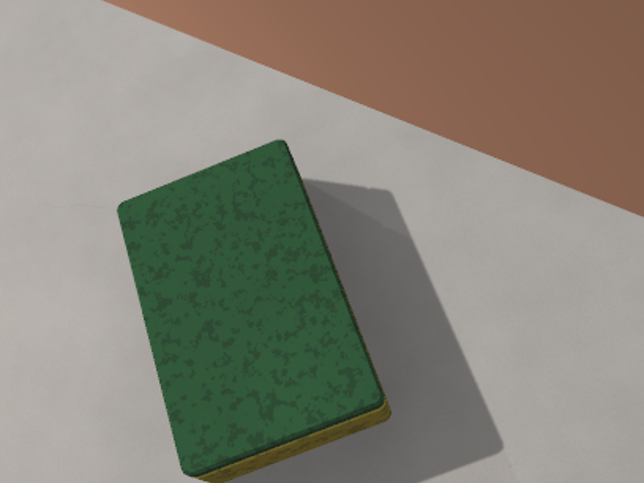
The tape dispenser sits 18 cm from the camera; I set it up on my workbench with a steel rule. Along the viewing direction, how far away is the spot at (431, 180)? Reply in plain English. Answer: Depth: 28.3 cm.
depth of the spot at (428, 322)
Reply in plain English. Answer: Looks like 26.1 cm.
